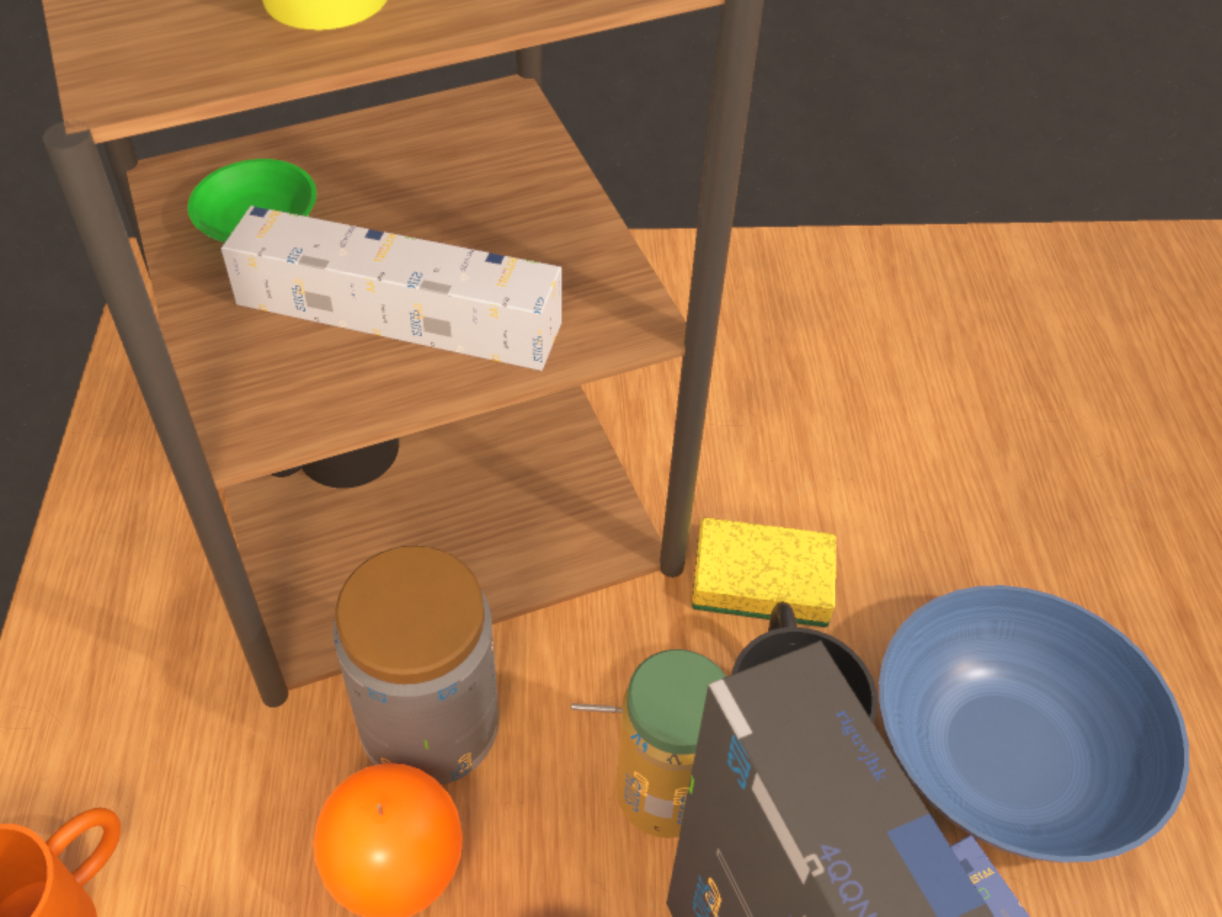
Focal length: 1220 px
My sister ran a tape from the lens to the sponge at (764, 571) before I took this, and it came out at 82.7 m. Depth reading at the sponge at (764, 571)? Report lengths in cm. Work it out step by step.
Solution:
82.7 m can't be right, so I'll go by the picture.
Physical size ≈ 6.3 cm
Edge pixels: (760, 617), (772, 526)
Apparent size = √((772 - 760)² + (617 - 526)²) = 92 px
Depth = focal length × physical size / apparent size = 1220 × 6.3 / 92 = 83.5 cm
